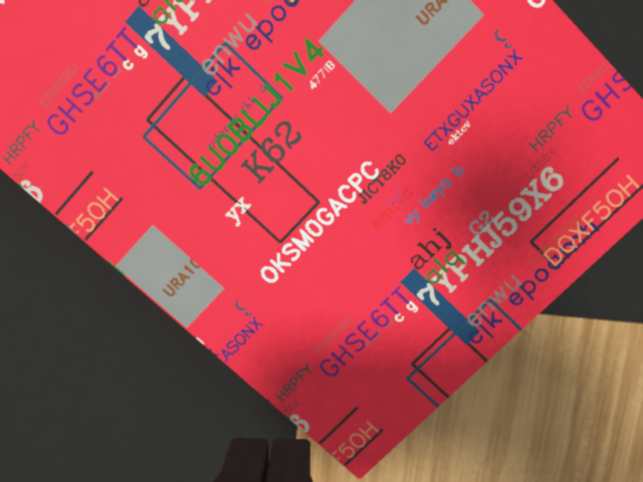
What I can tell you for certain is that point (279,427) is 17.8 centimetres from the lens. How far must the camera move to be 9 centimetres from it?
8.8 centimetres
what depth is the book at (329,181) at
13.8 centimetres
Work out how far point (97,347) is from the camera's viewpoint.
17.3 centimetres
